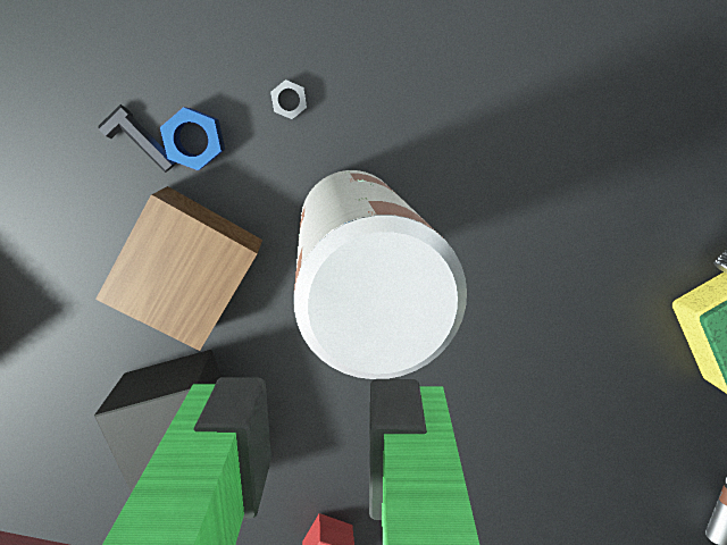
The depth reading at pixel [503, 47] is 0.26 m.
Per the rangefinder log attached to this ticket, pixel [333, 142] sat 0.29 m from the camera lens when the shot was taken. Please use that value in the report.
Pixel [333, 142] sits 0.29 m from the camera.
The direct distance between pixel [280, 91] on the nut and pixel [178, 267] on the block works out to 0.11 m.
